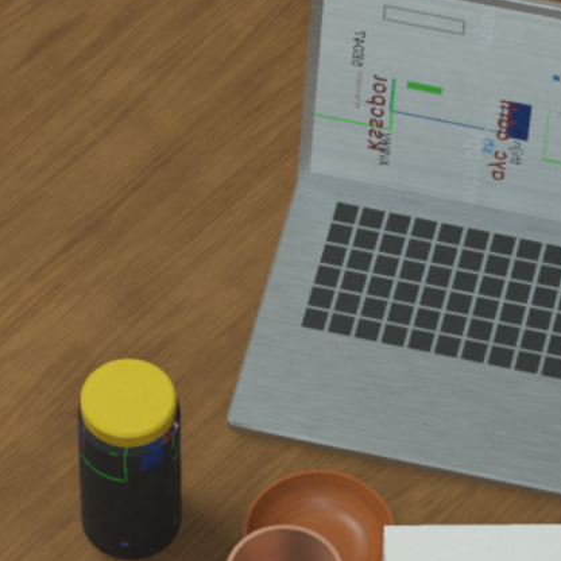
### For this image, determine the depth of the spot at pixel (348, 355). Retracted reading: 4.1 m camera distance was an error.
3.45 m.

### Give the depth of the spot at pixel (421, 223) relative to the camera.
3.52 m.

